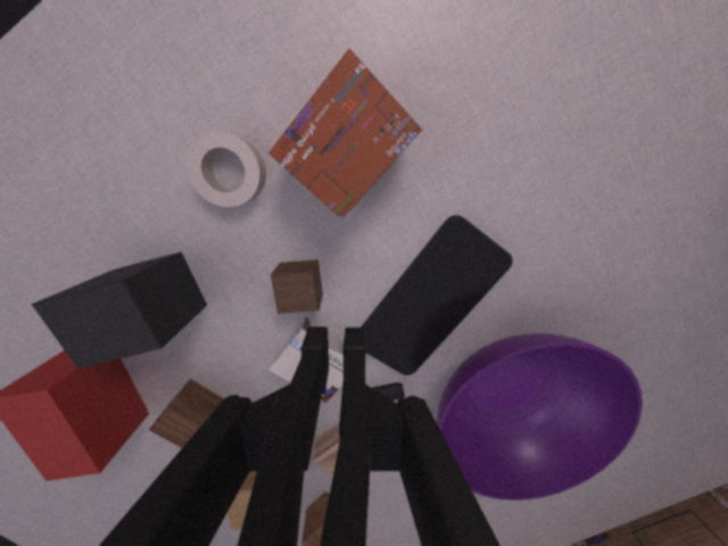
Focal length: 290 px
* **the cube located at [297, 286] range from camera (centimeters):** 23.4
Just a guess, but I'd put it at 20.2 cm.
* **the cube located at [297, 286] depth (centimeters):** 23.4
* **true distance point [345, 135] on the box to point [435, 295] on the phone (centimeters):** 16.1
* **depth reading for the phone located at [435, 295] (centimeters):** 27.1
